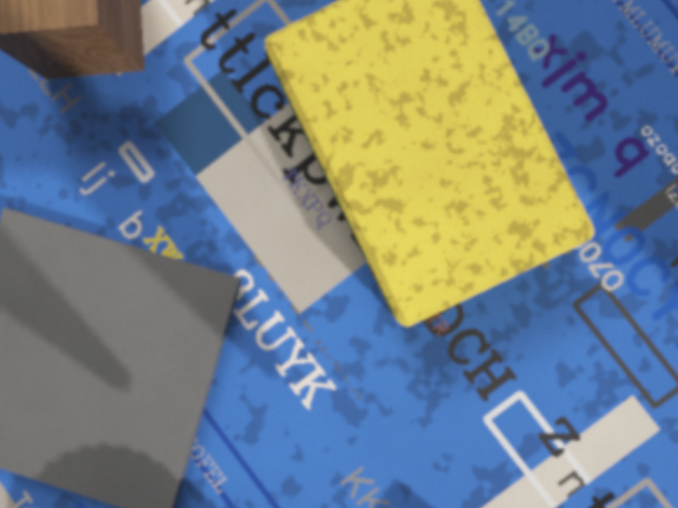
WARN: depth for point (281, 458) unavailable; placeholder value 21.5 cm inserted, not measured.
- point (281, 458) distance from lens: 17.3 cm
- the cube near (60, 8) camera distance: 14.7 cm
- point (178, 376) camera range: 17.1 cm
